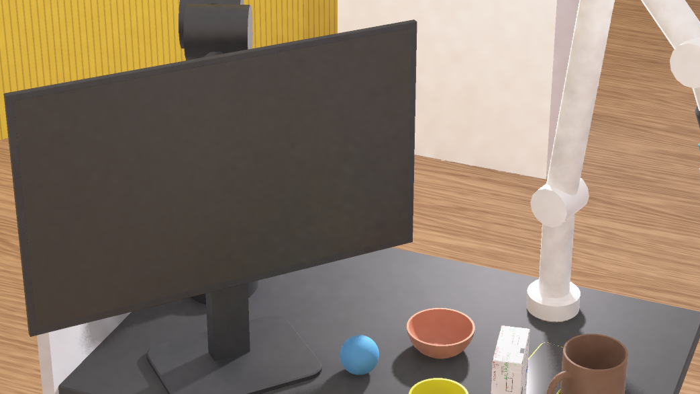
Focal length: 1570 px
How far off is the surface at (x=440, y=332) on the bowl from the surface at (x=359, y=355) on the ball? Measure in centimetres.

17

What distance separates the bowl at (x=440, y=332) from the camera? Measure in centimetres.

235

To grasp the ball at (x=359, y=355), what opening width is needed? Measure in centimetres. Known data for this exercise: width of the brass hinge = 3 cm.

6

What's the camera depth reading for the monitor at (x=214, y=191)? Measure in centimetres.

214

